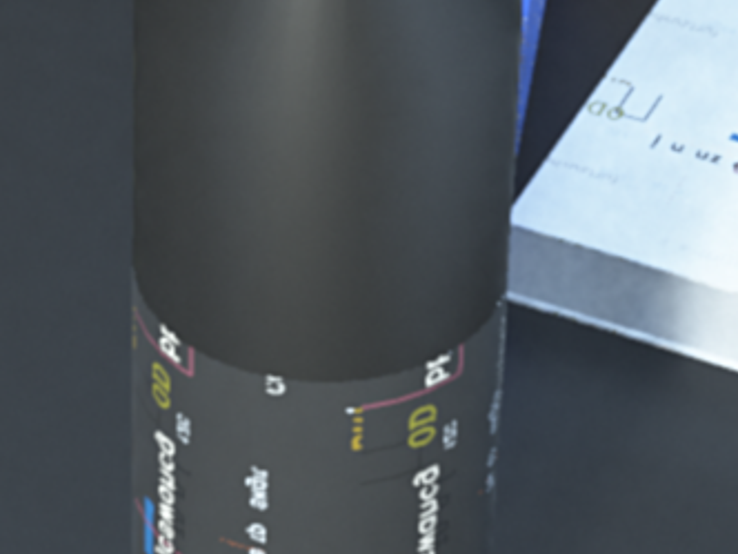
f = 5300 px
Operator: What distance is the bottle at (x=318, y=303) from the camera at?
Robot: Approximately 1191 mm.
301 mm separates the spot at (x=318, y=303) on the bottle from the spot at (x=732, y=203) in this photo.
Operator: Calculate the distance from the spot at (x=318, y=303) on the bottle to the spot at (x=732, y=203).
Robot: Straight line: 301 mm.
